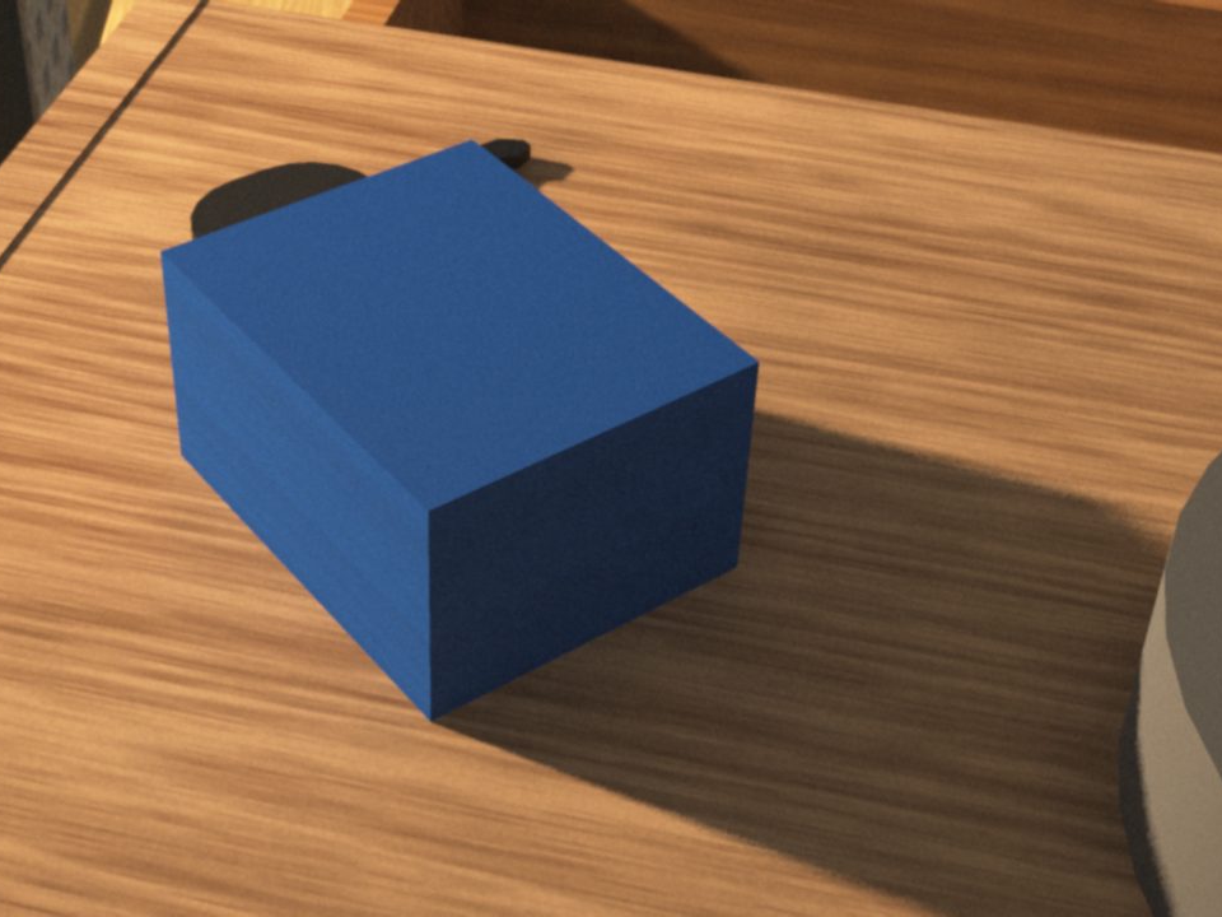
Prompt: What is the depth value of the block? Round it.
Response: approx. 23 centimeters

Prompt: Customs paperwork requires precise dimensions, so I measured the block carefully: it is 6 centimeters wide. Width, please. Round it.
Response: 6 centimeters

